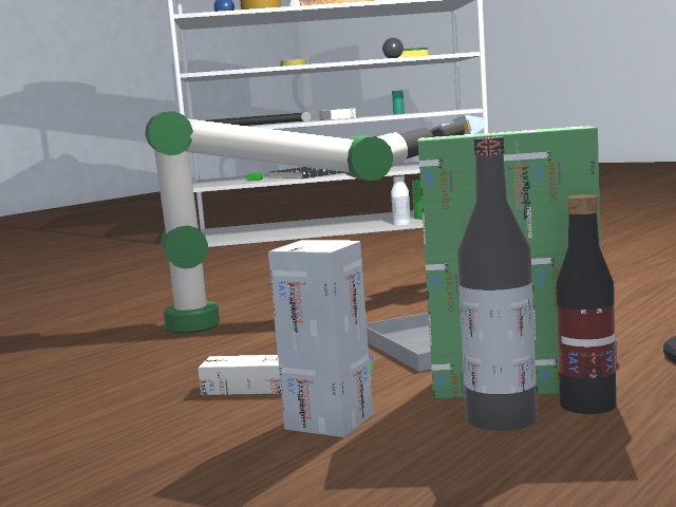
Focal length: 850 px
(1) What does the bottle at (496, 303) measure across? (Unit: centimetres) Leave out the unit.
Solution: 7.4
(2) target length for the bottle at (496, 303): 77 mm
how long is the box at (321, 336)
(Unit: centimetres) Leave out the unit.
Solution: 20.8
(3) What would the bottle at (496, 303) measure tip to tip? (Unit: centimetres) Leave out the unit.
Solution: 30.2
